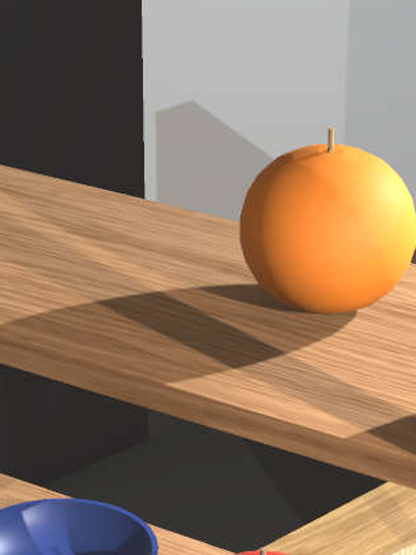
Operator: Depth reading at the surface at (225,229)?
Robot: Estimated at 841mm.
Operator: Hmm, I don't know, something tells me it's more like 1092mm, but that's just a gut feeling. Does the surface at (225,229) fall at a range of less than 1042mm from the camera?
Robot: Yes.
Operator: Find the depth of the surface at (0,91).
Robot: Roughly 2483mm from the viewpoint.
